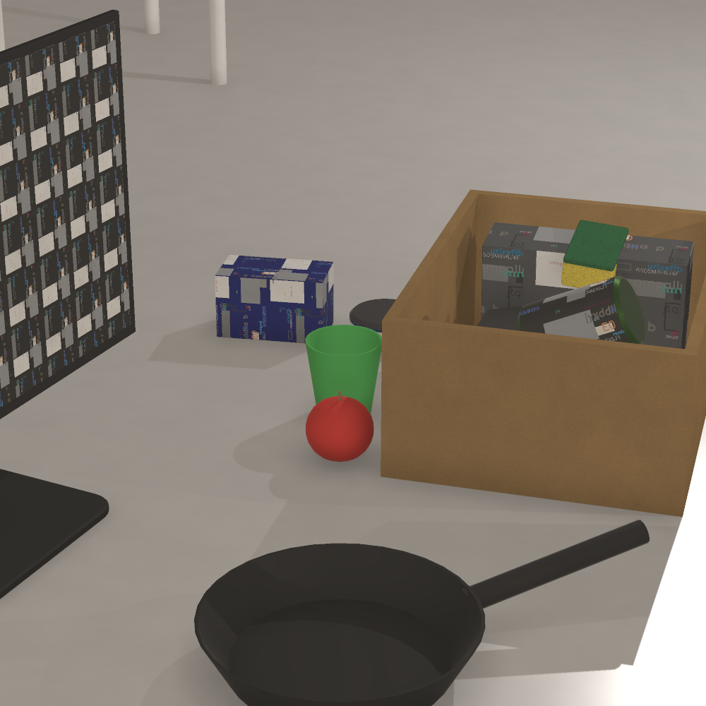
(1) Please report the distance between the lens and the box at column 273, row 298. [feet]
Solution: About 6.9 feet from the camera.
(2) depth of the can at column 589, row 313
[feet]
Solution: It's 5.8 feet away.
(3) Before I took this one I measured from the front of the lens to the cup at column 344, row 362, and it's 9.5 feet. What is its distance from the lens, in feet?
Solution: From what you told me, 9.5 feet.
